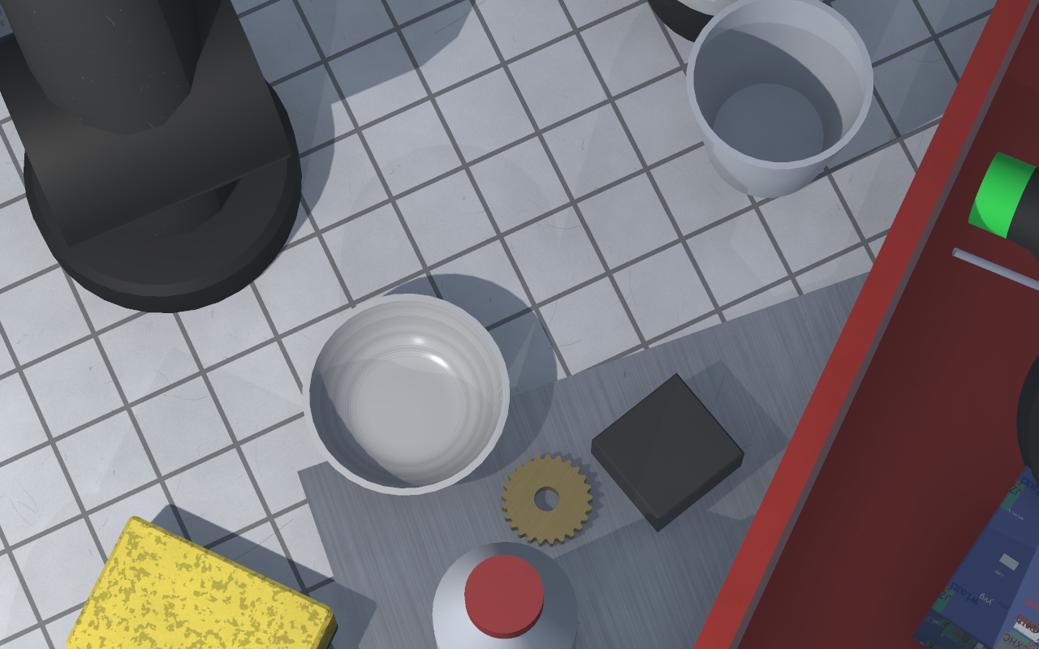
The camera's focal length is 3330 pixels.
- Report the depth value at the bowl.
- 142 cm
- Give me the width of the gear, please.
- 4 cm
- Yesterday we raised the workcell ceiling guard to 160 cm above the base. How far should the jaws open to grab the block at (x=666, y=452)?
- 5 cm
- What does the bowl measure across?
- 9 cm
